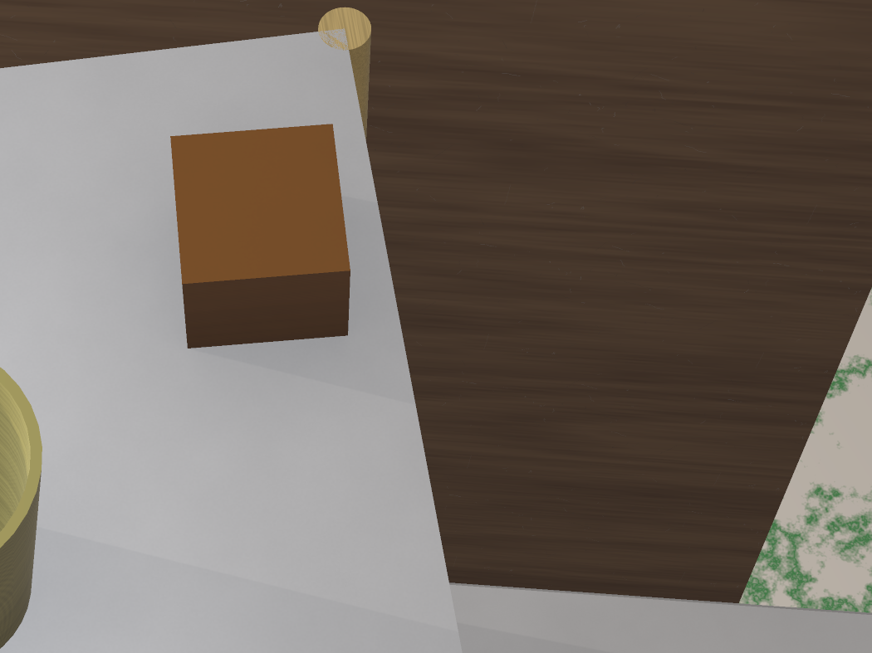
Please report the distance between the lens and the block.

0.679 m

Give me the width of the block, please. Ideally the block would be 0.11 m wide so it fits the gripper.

0.048 m

